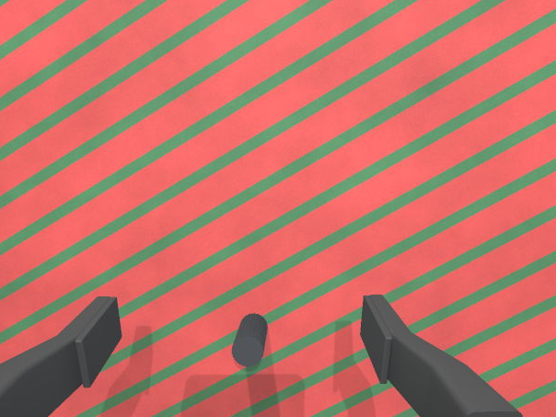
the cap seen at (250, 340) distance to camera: 16.6cm
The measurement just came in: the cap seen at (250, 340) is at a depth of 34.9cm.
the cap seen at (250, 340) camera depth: 34.9cm
